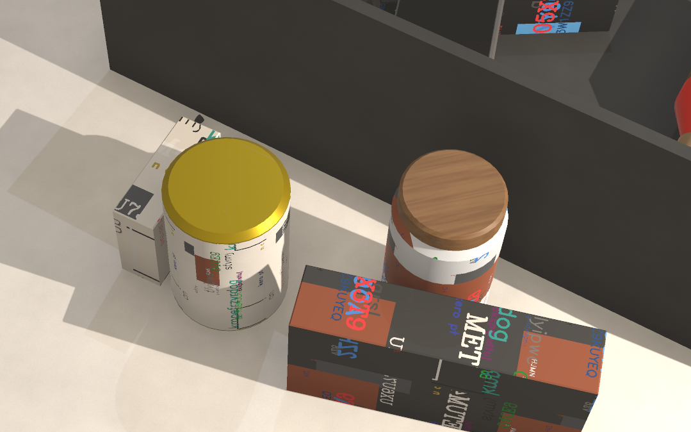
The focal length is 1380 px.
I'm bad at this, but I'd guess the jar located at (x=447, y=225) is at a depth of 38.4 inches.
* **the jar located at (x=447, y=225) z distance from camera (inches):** 29.5
